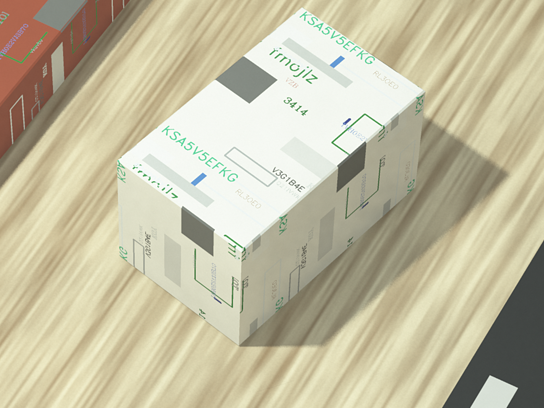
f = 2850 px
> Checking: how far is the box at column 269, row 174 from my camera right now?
1180 millimetres.
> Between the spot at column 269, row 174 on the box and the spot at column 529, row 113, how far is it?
165 millimetres.
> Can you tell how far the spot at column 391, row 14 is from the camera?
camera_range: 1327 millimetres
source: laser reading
1327 millimetres.
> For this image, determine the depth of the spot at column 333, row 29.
1230 millimetres.
